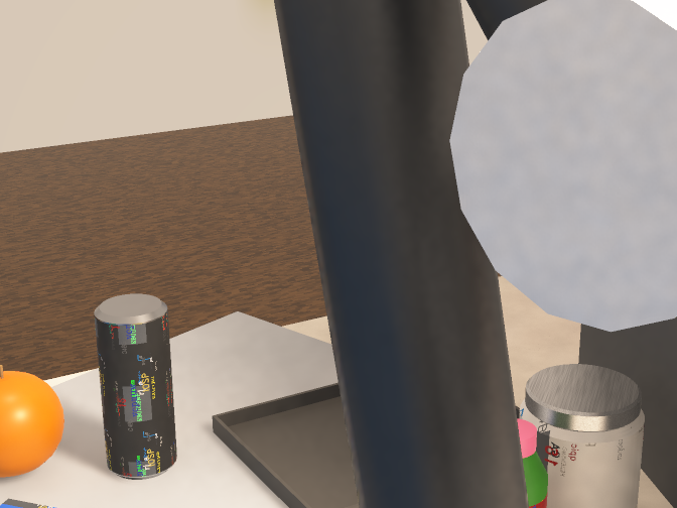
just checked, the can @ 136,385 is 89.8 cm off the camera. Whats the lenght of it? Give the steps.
Distance: about 89.8 cm (your figure)
Endpoints: (129, 294), (145, 478)
Apparent size = sqrt((145 - 129)^2 + (478 - 294)^2) = 185 px
Focal length: about 1200 px
Physical size = distance * apparent size / focal length = 89.8 * 185 / 1200 = 13.8 cm
